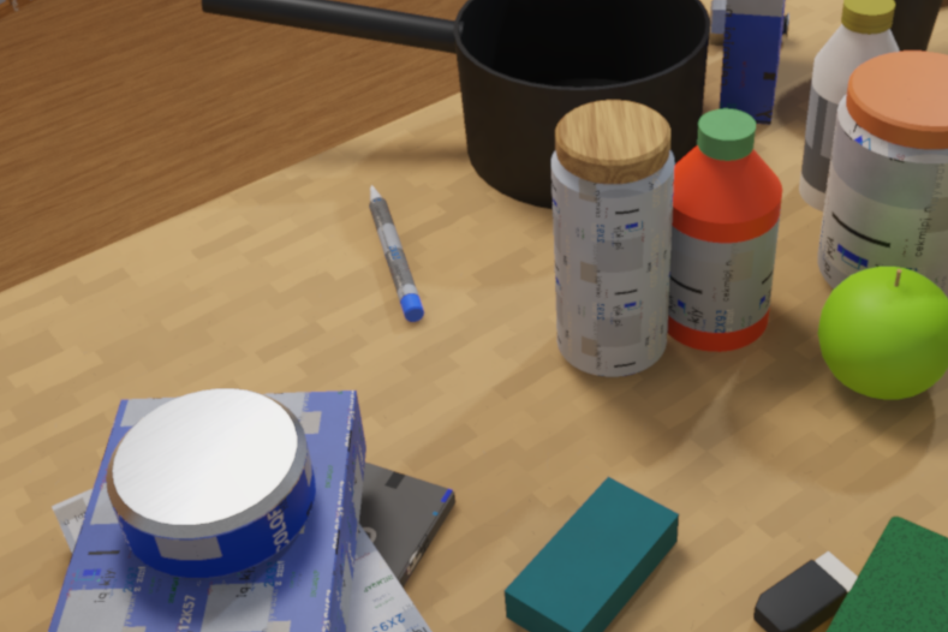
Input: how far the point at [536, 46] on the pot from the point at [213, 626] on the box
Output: 54.3 cm
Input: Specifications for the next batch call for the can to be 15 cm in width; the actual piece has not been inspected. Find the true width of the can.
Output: 8.2 cm
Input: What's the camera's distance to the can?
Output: 53.1 cm
